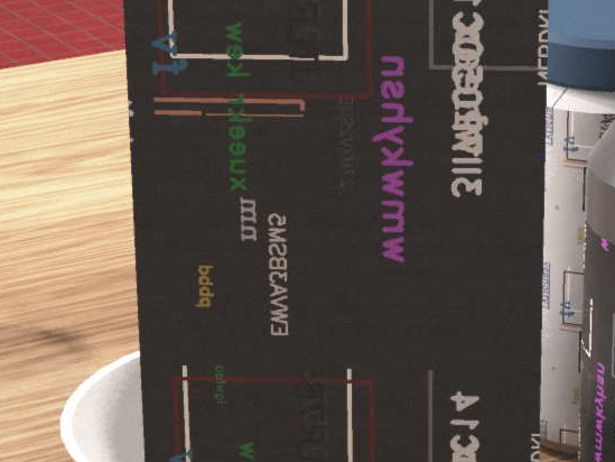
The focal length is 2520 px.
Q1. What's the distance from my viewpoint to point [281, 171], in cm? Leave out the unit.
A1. 35.7

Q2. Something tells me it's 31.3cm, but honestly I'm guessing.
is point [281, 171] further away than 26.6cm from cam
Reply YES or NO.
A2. YES

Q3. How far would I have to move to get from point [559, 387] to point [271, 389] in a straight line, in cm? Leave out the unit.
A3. 37.7

